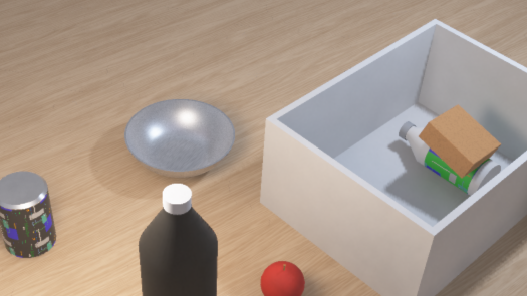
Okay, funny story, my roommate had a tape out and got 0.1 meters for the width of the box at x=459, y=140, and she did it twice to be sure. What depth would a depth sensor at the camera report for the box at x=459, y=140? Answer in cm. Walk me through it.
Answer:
Actual size = 10.0 cm (given)
Endpoints: (435, 117), (482, 162)
Size in pixels = √((482 − 435)² + (162 − 117)²) = 65 px
Focal length ≈ 830 px
Depth = focal length × actual size / size in pixels = 830 × 10.0 / 65 = 127.7 cm
